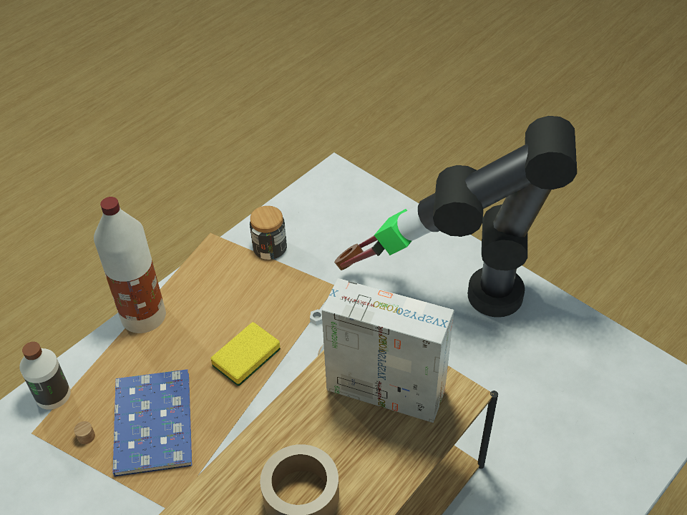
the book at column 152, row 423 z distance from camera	1.59 m
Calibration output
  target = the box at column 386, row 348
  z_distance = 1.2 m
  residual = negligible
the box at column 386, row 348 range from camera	1.2 m
